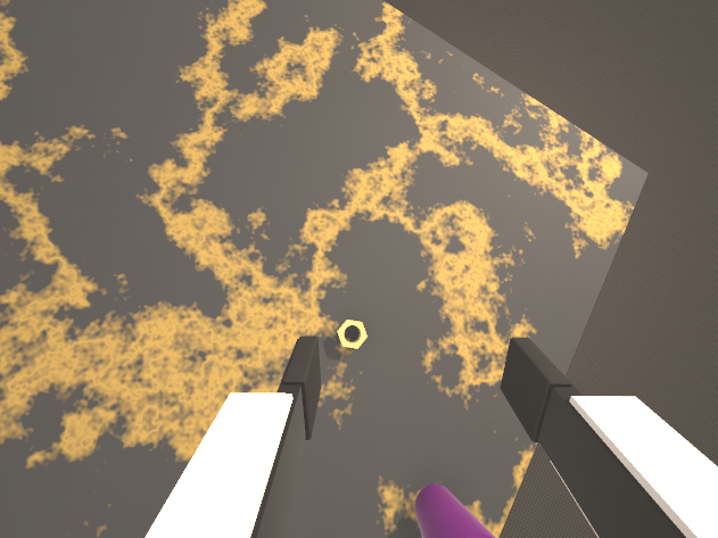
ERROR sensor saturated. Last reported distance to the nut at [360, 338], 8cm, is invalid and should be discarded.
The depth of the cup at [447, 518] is 27cm.
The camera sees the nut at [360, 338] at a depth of 34cm.
